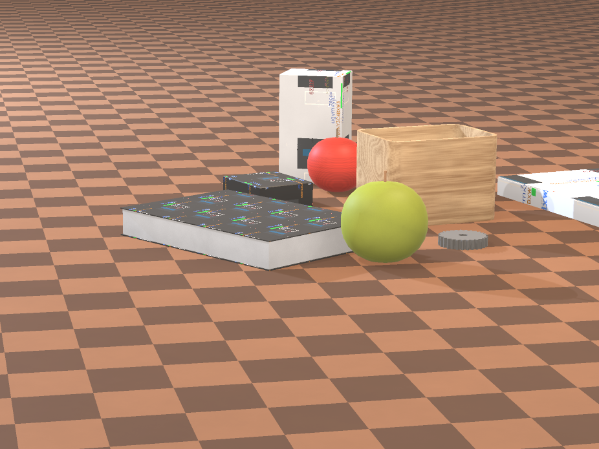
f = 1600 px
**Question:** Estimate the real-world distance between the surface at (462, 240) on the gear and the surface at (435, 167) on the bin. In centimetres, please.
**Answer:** Just about 12.6 cm.

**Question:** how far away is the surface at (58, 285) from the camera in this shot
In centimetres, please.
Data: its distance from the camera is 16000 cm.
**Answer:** It looks closer to 138 cm, so I'd double-check that 16000 cm.

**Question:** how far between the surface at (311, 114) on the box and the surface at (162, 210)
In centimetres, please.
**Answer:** Approximately 34.2 cm.

